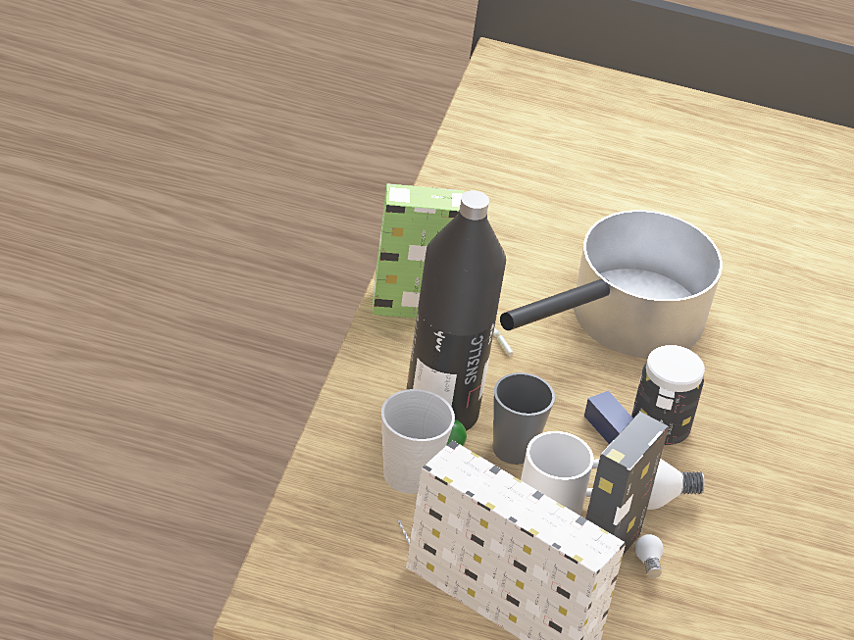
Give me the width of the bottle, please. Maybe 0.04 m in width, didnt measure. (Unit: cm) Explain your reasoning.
Depth ≈ 231.9 cm
Opposite edges: (419, 301), (496, 315)
Size in pixels = √((496 - 419)² + (315 - 301)²) = 78 px
Focal length ≈ 2120 px
Actual size = depth · size in pixels / focal length = 231.9 · 78 / 2120 = 8.5 cm
